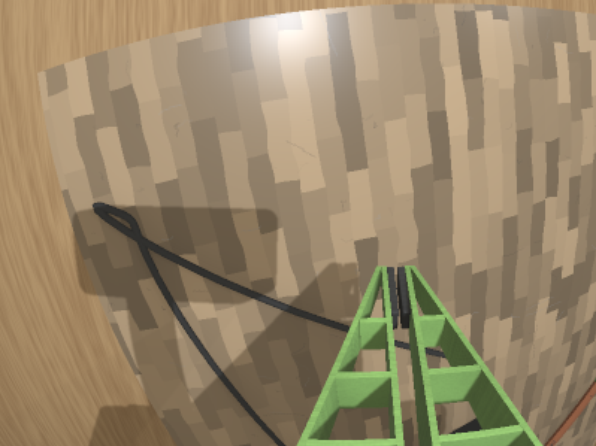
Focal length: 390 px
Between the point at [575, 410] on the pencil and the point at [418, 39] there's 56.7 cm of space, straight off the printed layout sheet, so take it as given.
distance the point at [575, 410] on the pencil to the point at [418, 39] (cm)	56.7
